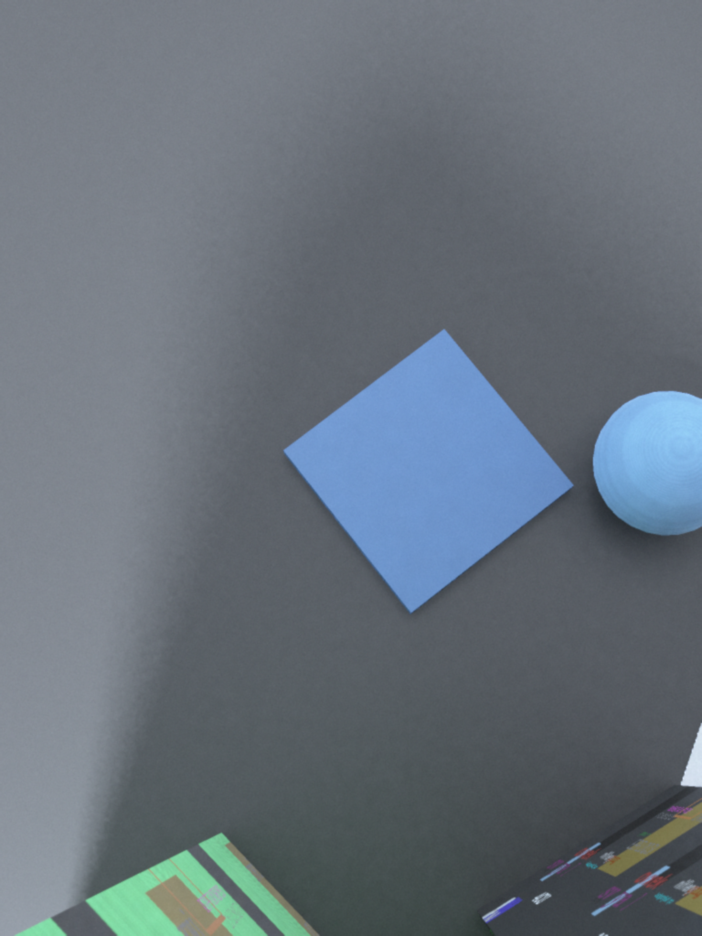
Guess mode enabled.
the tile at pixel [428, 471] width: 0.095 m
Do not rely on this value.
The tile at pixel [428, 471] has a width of 0.054 m.
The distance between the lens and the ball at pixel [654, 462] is 0.334 m.
